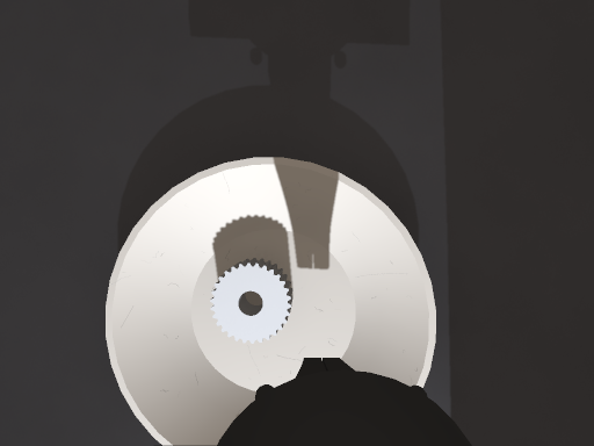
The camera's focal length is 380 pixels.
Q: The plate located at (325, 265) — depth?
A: 7.2 inches
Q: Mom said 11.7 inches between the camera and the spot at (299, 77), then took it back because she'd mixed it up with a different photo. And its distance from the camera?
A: 7.3 inches
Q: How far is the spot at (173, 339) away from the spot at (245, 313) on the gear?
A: 1.6 inches
